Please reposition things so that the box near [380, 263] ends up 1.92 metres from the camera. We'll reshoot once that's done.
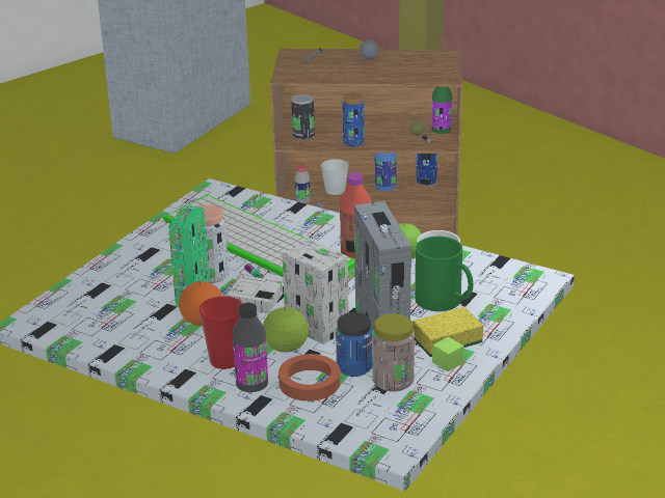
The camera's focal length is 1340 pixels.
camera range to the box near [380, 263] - 2.29 metres
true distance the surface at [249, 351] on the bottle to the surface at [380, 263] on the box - 0.27 metres
